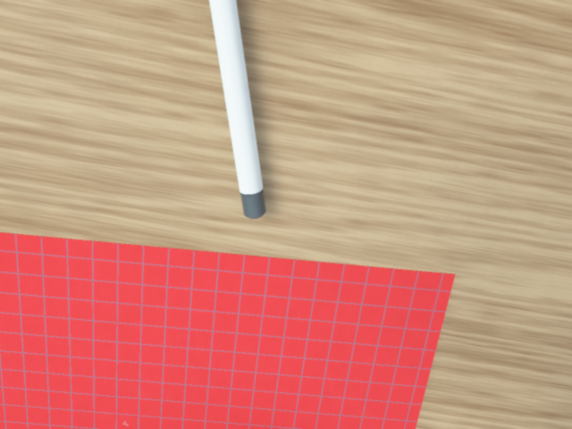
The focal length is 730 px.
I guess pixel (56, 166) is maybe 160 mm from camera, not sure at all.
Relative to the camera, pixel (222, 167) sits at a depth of 224 mm.
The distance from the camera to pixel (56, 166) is 223 mm.
